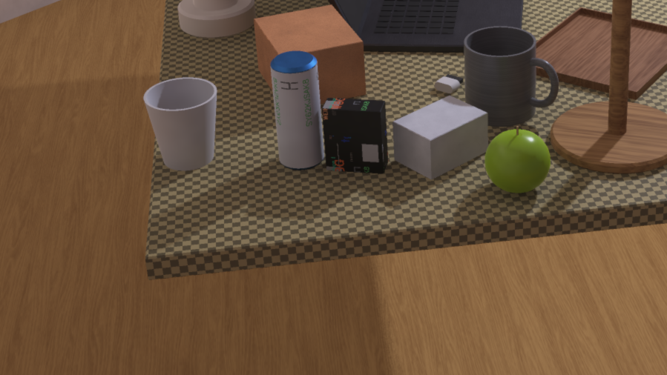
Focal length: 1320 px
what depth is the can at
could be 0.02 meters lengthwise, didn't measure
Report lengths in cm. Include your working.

True size ≈ 14.0 cm
Edge pixels: (292, 51), (303, 169)
Size in the image = √((303 − 292)² + (169 − 51)²) = 119 px
Distance from the camera = focal length × true size ÷ size in the image = 1320 × 14.0 ÷ 119 = 155.3 cm
